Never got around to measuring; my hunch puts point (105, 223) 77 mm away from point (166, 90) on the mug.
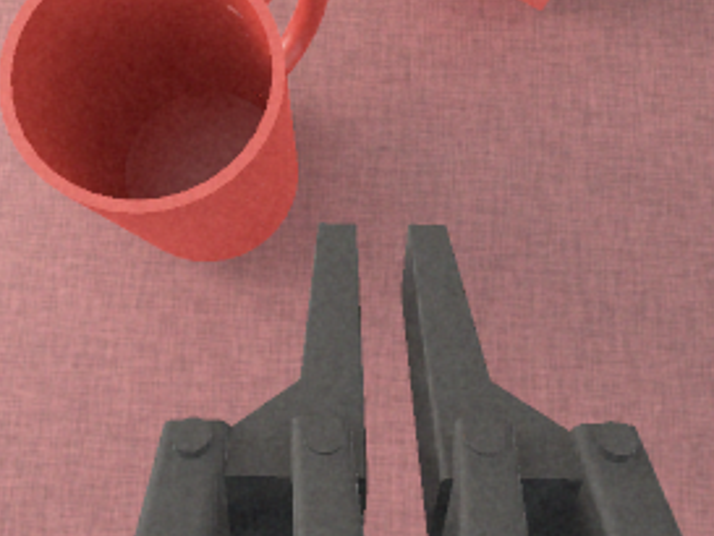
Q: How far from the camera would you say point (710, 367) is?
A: around 294 mm
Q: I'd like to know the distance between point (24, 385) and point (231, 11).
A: around 162 mm
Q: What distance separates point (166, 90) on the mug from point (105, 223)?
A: around 56 mm
